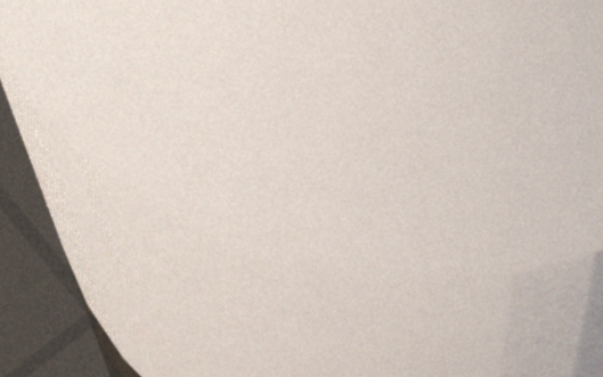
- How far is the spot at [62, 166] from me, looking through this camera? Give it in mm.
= 250
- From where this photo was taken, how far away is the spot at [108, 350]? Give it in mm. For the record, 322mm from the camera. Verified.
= 322
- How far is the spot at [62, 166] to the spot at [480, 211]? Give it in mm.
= 44
